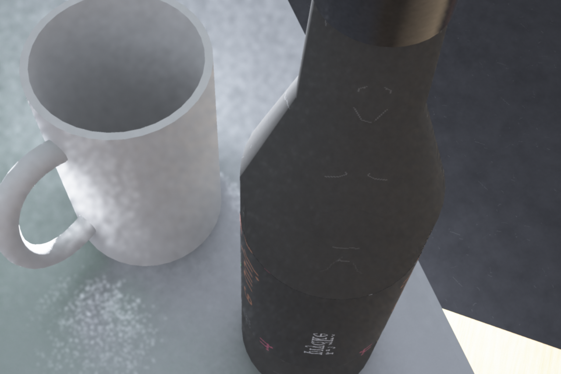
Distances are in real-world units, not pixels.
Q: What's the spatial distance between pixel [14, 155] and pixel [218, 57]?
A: 11.8 cm
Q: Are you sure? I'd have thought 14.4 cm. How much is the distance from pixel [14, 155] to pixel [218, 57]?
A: 11.8 cm
